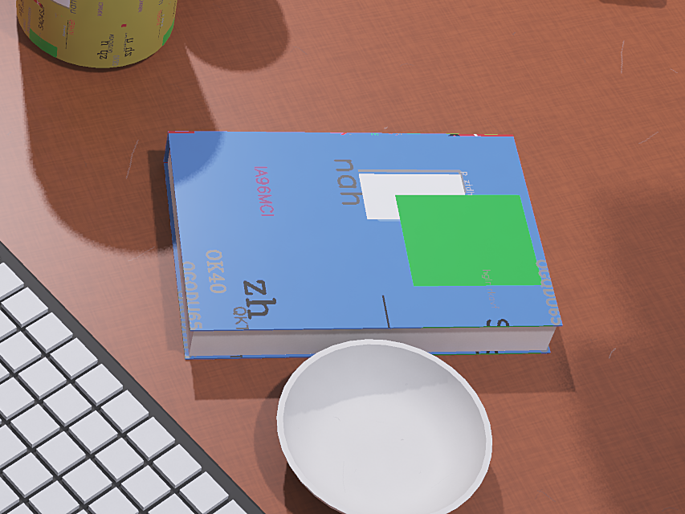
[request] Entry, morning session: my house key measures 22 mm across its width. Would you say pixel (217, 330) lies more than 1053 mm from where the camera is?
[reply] No.
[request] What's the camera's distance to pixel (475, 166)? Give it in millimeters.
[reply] Approx. 995 mm.
